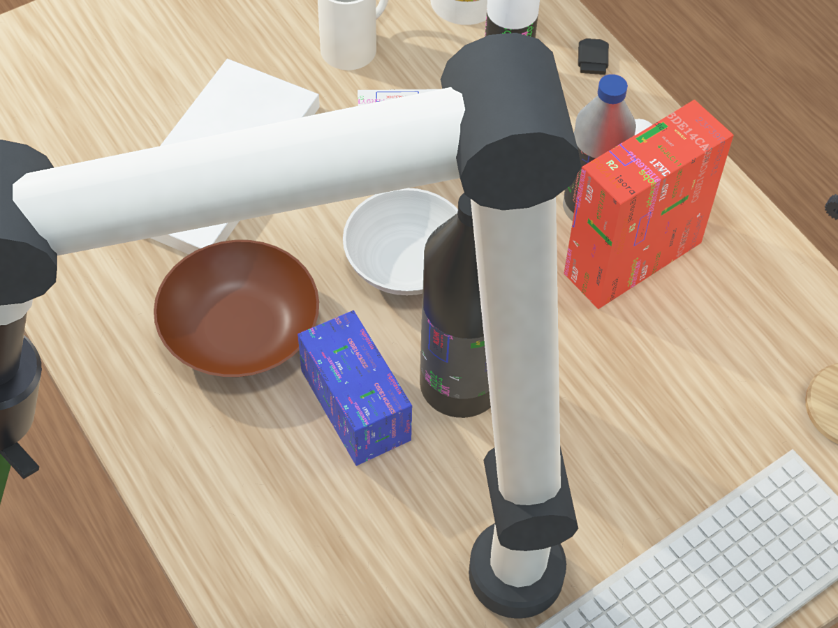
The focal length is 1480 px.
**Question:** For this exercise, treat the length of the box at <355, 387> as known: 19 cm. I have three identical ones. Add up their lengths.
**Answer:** 57 cm

